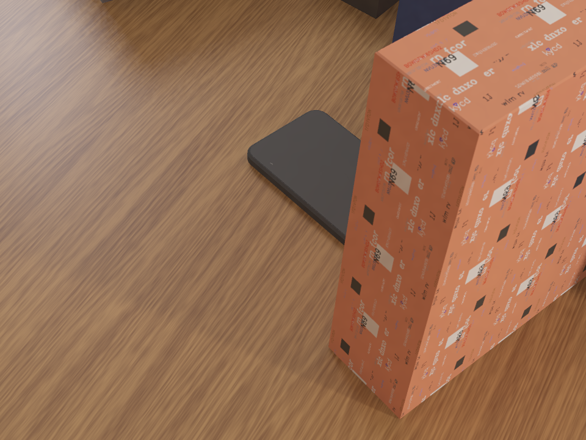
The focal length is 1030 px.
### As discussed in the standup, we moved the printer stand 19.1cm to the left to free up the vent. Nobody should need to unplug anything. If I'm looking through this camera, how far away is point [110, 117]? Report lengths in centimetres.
70.5

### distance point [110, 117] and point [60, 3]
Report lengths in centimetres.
13.1

